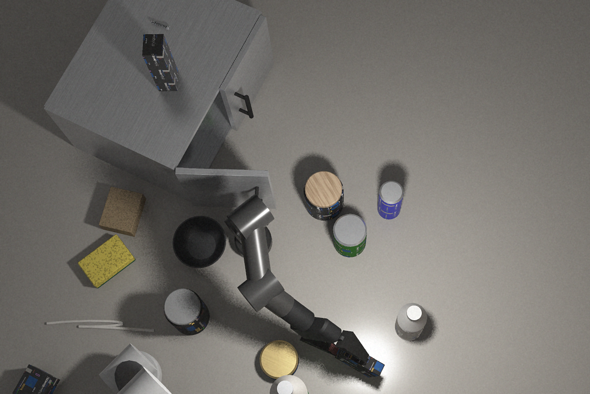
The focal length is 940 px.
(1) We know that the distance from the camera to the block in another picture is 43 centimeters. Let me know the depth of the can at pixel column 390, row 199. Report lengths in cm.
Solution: 204
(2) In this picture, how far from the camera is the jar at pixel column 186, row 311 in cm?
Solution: 199
